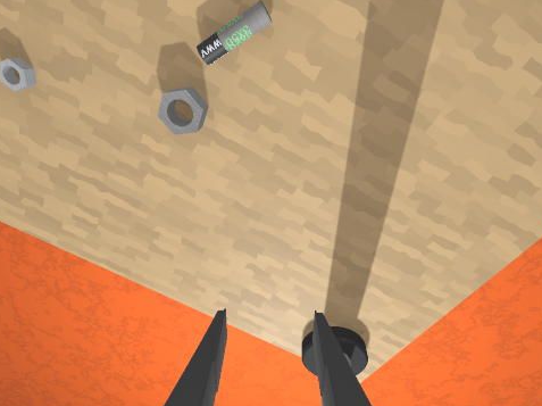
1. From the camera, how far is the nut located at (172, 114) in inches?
11.4
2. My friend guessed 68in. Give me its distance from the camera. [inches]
11.4
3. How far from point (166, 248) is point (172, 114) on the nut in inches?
6.8
